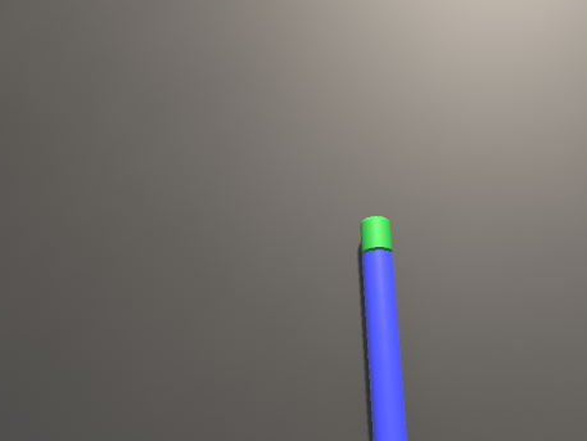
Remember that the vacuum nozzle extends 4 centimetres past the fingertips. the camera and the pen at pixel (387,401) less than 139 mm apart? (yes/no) no
